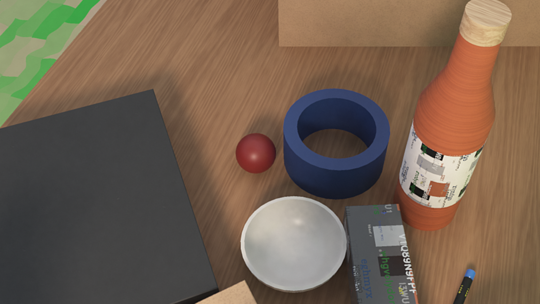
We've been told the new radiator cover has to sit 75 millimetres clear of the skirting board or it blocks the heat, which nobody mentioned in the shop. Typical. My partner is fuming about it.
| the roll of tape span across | 98 millimetres |
